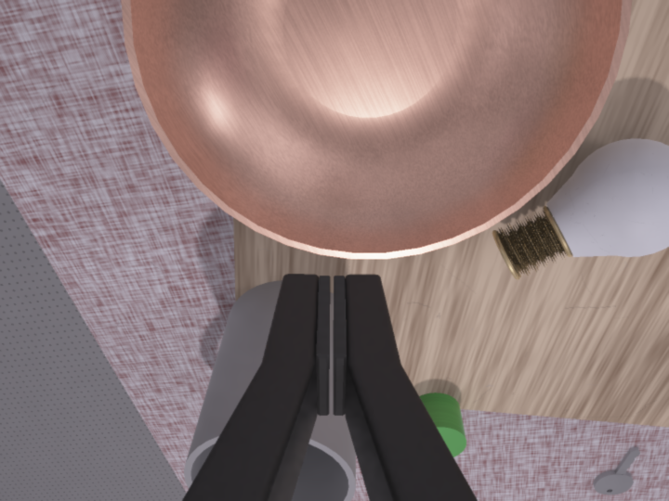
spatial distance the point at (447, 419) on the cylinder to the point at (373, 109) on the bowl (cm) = 19.3
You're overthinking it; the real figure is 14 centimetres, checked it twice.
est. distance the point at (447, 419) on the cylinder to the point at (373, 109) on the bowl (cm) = 14
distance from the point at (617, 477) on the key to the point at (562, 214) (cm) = 18.6
